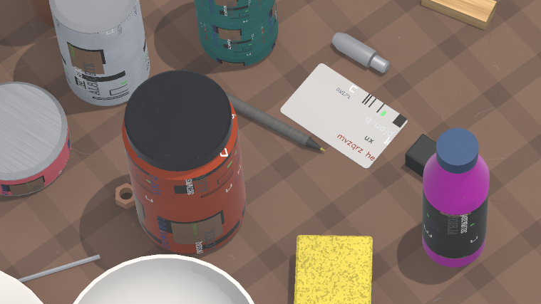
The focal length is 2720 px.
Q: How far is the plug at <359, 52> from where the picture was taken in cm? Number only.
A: 212
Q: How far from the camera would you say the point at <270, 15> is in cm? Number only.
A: 209
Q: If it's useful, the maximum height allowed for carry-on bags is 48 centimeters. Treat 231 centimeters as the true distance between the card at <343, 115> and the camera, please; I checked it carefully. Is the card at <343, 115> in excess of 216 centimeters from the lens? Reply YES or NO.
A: YES.
